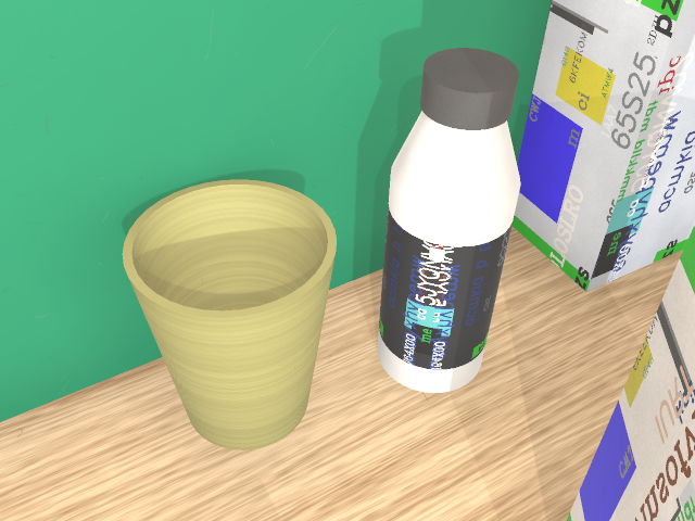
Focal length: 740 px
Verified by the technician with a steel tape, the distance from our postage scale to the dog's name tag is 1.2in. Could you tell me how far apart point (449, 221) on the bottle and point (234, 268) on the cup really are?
Estimated: 3.6in.
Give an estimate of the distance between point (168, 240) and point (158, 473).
It's about 3.4in.
